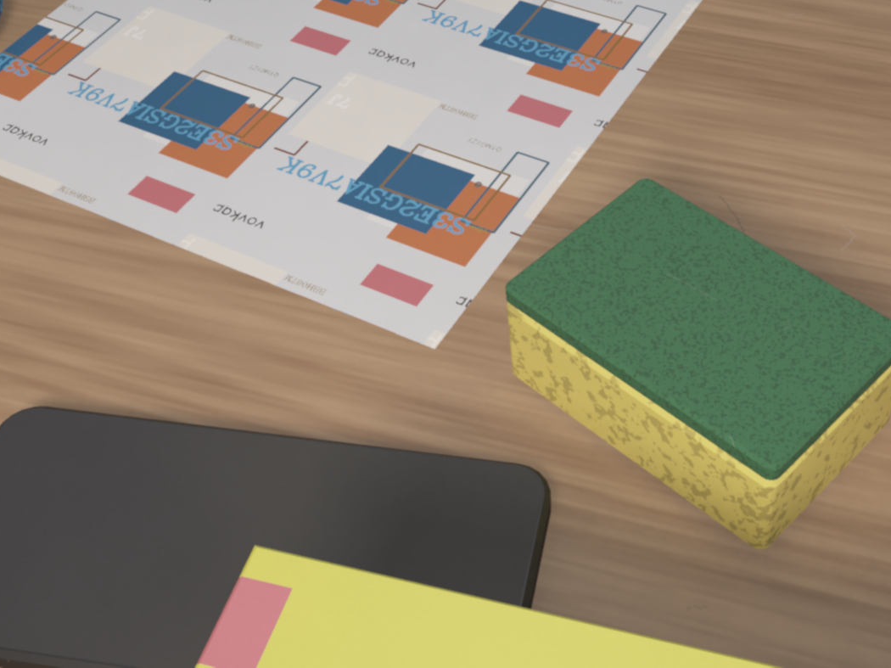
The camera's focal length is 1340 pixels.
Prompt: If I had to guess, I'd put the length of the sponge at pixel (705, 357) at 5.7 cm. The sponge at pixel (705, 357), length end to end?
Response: 9.3 cm

